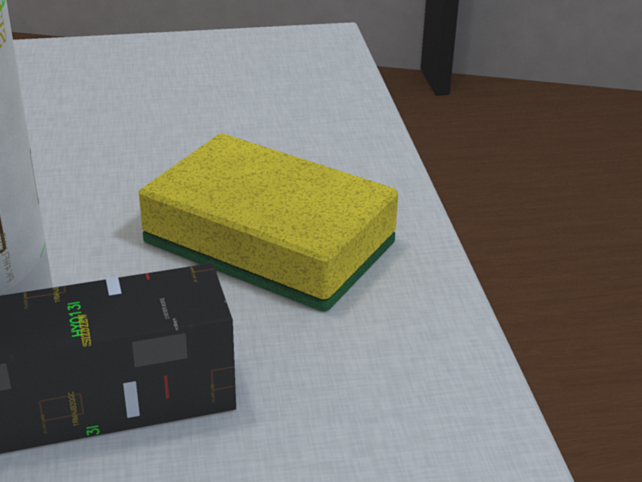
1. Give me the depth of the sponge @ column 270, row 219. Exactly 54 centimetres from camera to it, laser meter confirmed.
Measured from the camera, the sponge @ column 270, row 219 is 54 centimetres away.
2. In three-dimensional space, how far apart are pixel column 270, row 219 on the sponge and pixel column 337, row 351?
From pixel column 270, row 219 on the sponge to pixel column 337, row 351 it is 8.1 centimetres.
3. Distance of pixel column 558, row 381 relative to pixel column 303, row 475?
Between pixel column 303, row 475 and pixel column 558, row 381, the distance is 163.6 centimetres.
